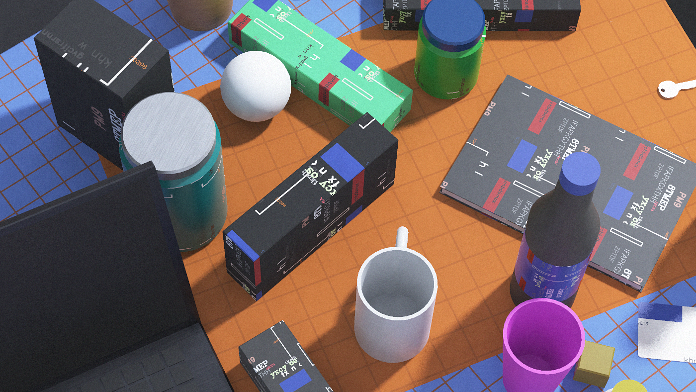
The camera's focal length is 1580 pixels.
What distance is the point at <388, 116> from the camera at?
About 4.8 feet.
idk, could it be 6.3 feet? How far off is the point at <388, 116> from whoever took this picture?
About 4.8 feet.
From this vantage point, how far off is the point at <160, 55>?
About 4.5 feet.
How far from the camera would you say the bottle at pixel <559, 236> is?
About 4.2 feet.
